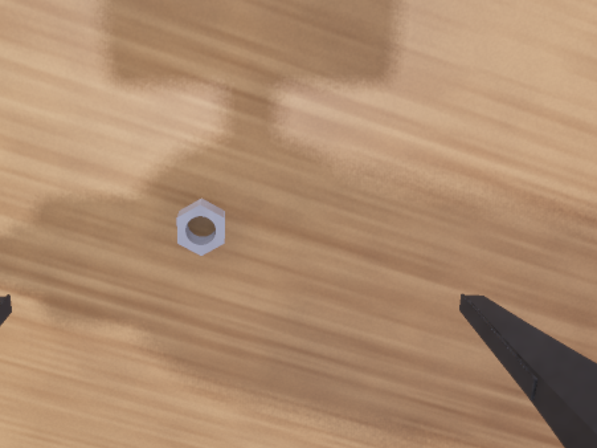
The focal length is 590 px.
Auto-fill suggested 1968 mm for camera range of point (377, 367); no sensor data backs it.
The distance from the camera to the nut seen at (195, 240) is 164 mm.
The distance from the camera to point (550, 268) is 182 mm.
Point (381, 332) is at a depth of 183 mm.
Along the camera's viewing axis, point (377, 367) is 187 mm out.
